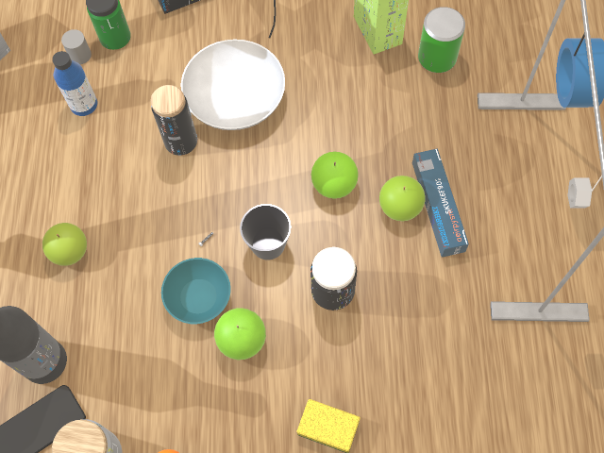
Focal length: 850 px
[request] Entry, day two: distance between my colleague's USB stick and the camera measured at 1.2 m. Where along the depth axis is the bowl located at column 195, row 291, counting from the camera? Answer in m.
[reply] 1.45 m.
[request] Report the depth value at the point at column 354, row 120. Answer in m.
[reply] 1.57 m.
